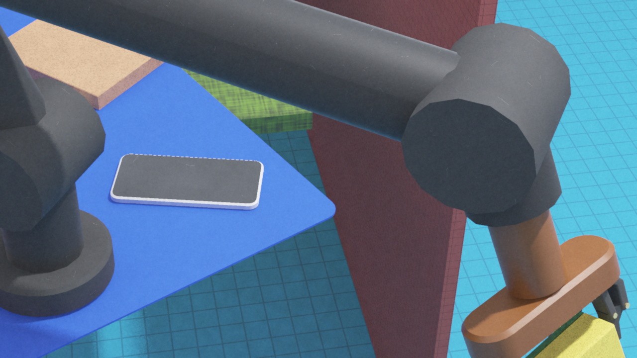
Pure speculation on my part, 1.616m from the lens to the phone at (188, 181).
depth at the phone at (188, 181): 1.202m.
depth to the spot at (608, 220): 2.354m.
